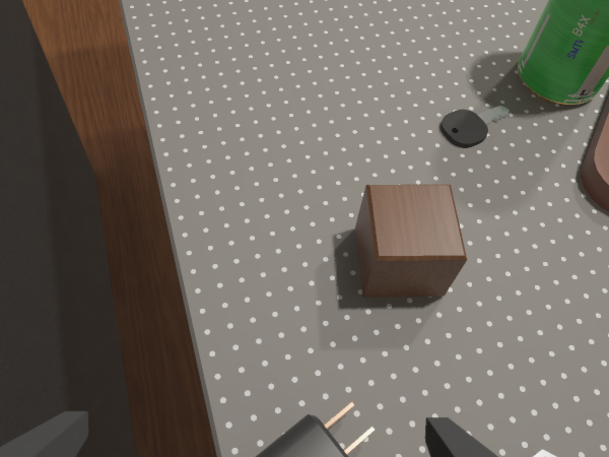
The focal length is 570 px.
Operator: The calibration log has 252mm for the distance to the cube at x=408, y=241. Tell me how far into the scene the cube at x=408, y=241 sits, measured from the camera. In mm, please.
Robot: 252mm
